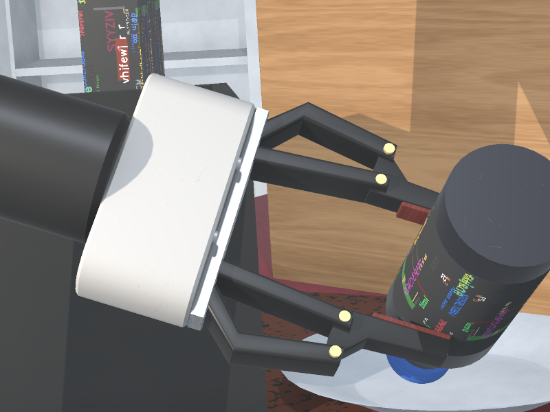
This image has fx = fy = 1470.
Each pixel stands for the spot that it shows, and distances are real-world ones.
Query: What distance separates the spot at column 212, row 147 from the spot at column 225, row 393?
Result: 44.1 centimetres
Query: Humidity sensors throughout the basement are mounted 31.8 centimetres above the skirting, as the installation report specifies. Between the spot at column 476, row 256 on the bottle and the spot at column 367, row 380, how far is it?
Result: Close to 58.6 centimetres.
